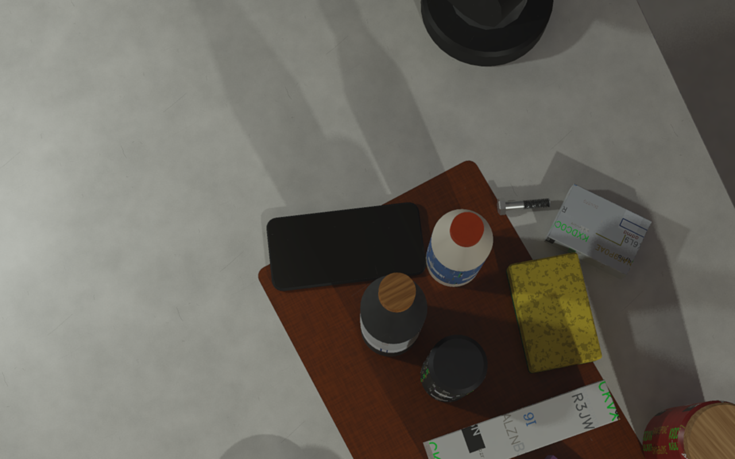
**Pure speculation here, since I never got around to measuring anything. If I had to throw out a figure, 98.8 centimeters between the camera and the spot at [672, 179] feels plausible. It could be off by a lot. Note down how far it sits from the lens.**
~109.6 centimeters

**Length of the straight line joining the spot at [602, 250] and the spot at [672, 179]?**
~12 centimeters

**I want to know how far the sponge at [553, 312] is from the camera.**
~103.7 centimeters

